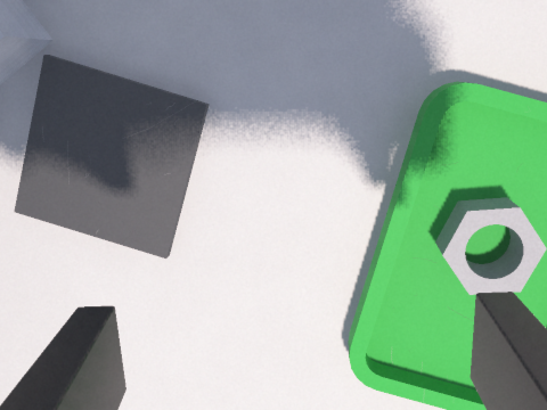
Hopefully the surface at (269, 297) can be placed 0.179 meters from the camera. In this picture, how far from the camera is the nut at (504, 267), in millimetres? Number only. 179
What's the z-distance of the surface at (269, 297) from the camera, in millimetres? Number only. 200
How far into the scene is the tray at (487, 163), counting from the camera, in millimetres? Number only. 180
